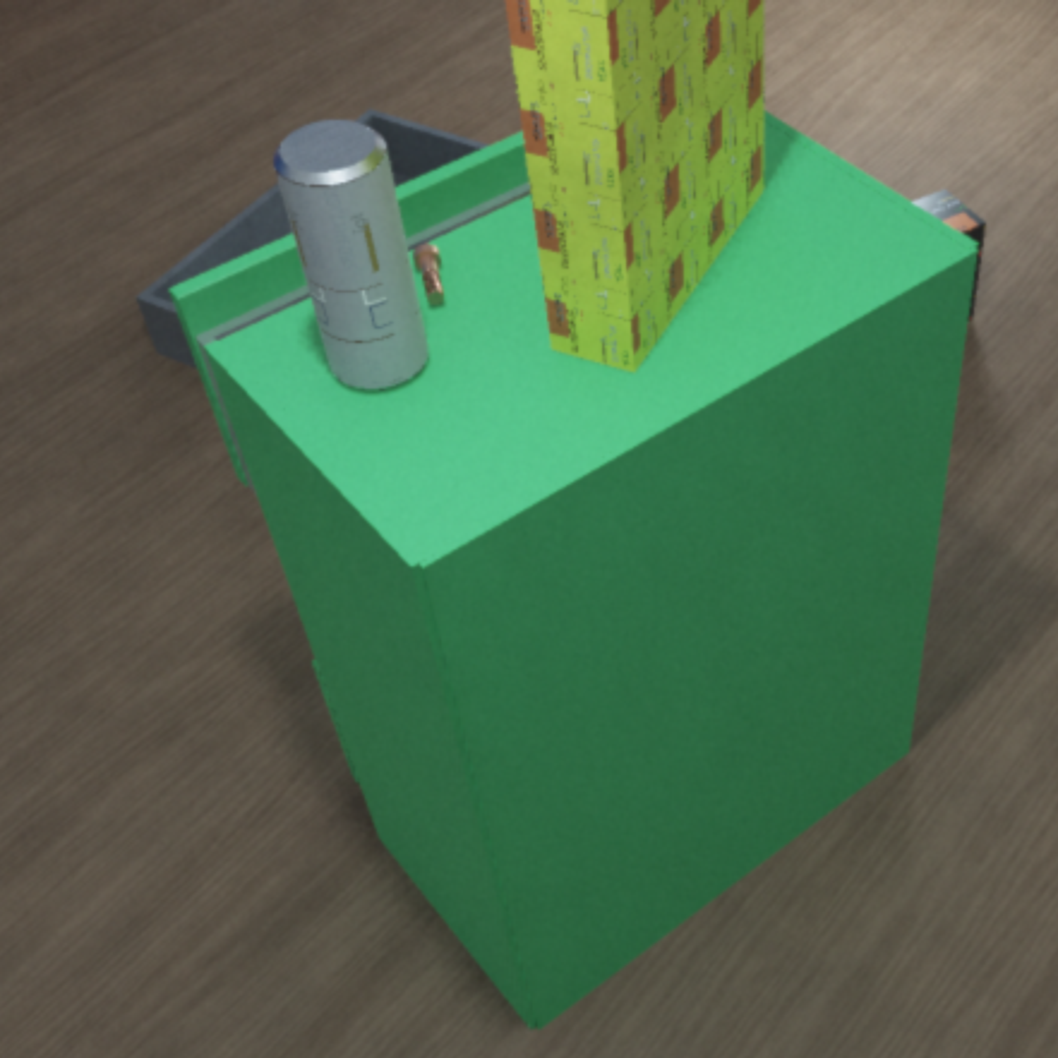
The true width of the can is 5cm.
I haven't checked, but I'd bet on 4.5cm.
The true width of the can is 5cm.
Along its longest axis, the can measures 13.8cm.
